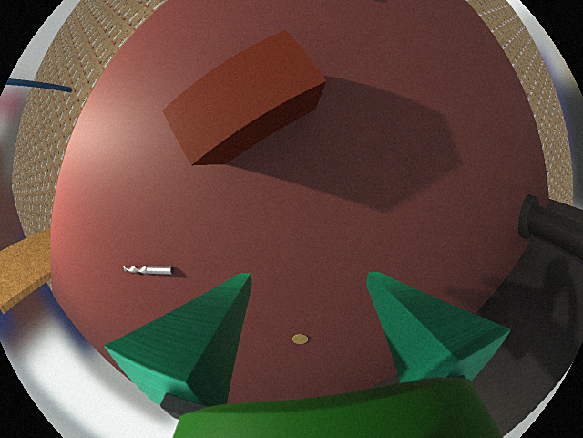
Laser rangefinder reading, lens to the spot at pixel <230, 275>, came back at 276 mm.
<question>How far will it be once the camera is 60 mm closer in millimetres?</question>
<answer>216 mm.</answer>
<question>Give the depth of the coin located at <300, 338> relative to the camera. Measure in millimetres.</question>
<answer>308 mm.</answer>
